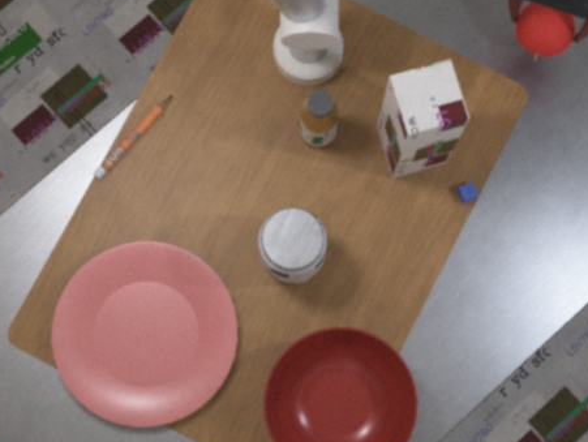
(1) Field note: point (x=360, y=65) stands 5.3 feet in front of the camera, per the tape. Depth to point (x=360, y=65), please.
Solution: 5.3 feet
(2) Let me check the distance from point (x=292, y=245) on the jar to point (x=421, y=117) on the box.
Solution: 0.7 feet
